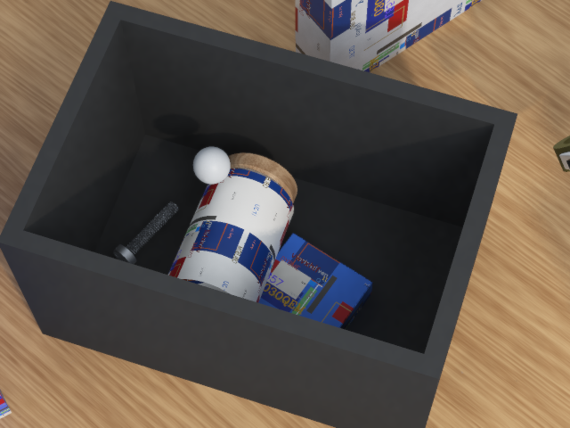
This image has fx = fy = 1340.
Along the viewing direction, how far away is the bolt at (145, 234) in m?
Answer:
approx. 1.051 metres
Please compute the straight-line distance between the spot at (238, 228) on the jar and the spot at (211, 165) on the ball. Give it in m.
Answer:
approx. 0.052 metres
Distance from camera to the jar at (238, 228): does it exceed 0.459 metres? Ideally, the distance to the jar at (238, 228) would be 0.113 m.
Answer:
yes
